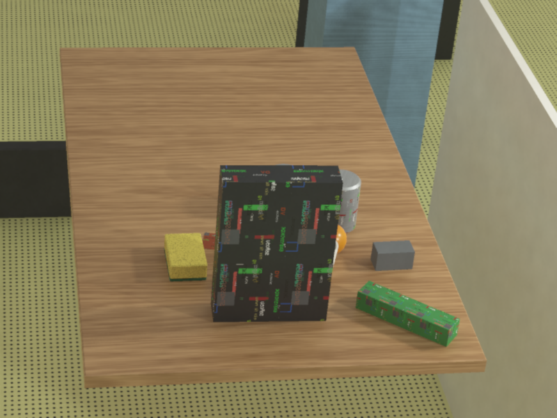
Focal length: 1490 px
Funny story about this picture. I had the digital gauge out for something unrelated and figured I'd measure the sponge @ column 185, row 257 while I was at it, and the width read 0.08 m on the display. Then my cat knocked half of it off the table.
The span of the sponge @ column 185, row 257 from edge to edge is 0.08 m.
